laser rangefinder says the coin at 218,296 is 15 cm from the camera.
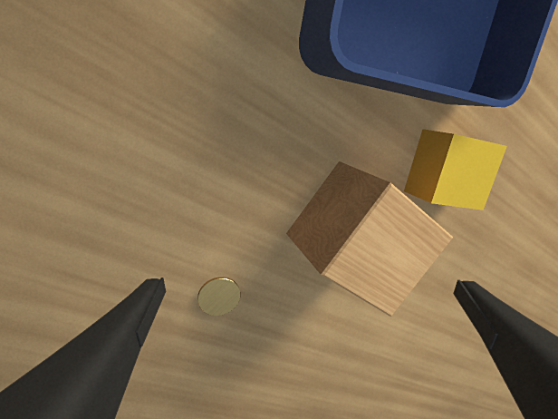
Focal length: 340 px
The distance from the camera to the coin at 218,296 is 15 cm.
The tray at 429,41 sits 14 cm from the camera.
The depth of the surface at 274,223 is 15 cm.
